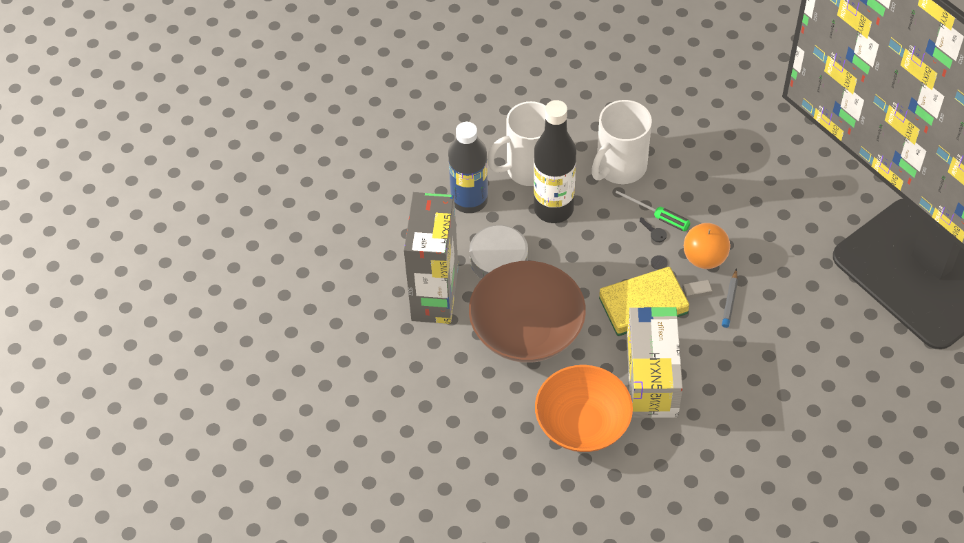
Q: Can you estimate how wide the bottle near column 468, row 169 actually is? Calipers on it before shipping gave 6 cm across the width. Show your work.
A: Real size = 6.0 cm (as stated)
Answer: 6.0 cm
